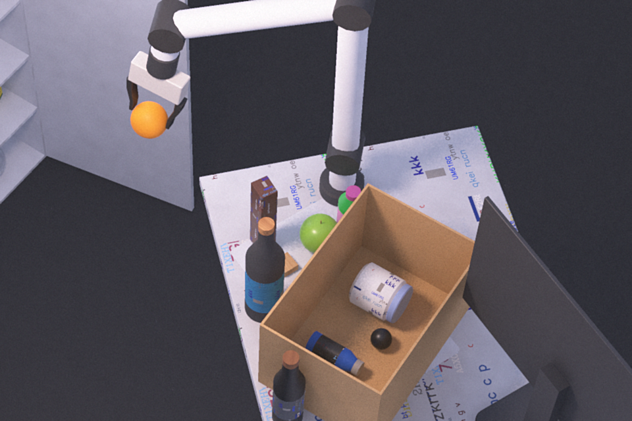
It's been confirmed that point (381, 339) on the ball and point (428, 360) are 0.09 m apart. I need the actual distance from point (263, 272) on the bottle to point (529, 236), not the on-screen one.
1.4 m.
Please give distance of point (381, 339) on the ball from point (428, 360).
0.09 m.
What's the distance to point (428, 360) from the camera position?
2.95 m.
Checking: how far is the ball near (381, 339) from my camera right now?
2.97 m.
